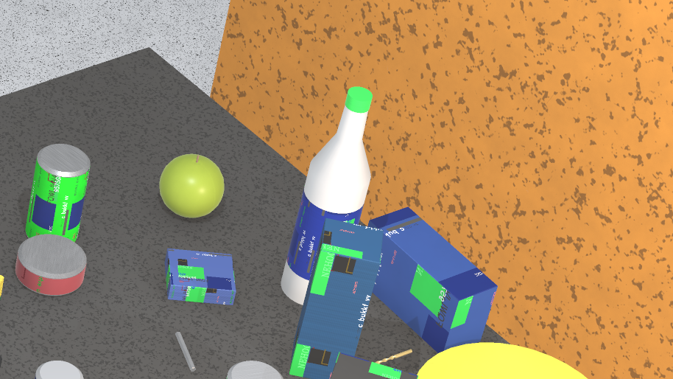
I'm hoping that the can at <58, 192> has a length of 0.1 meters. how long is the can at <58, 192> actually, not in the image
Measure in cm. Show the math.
Distance ≈ 309.3 cm
Edge pixels: (51, 234), (66, 144)
Size in pixels = √((66 − 51)² + (234 − 144)²) = 91 px
Focal length ≈ 2500 px
True size = distance × size in pixels / focal length = 309.3 × 91 / 2500 = 11.3 cm
